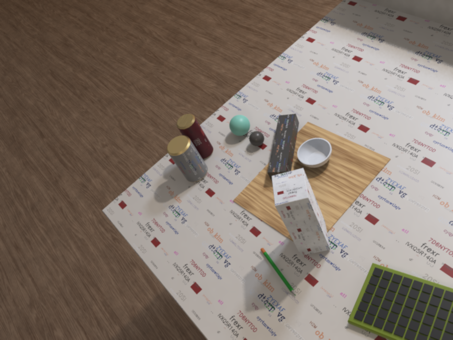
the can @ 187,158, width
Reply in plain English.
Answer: Close to 0.06 metres.
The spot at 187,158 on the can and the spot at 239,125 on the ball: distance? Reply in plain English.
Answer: roughly 0.18 metres
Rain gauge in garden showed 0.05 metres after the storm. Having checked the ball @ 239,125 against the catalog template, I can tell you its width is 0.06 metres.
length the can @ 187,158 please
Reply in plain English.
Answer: It's 0.15 metres long.
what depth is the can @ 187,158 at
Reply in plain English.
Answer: The camera is 1.37 metres from the can @ 187,158.
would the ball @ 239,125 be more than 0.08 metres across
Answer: No.
